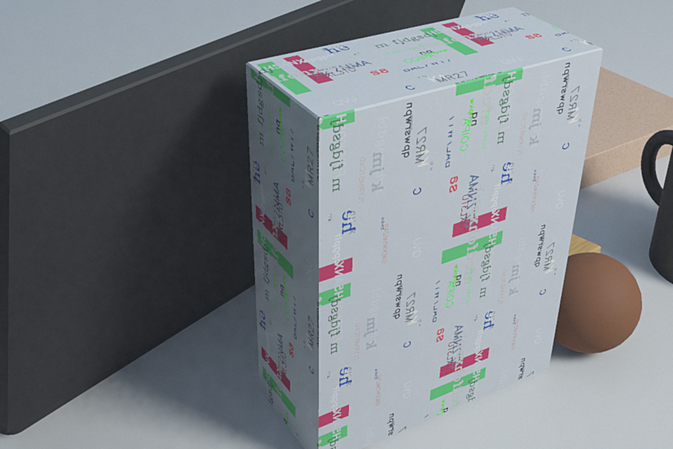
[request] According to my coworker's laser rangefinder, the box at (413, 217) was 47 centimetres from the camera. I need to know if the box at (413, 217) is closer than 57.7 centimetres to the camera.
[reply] Yes.
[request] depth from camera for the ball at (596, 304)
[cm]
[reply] The camera is 57.2 centimetres from the ball at (596, 304).
